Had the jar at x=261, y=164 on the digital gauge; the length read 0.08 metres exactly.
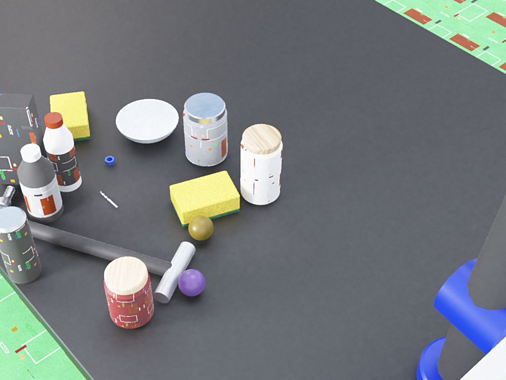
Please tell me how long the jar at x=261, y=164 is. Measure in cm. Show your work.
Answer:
True span = 8.0 cm (your figure)
There's nothing to calculate: the length is 8.0 cm.
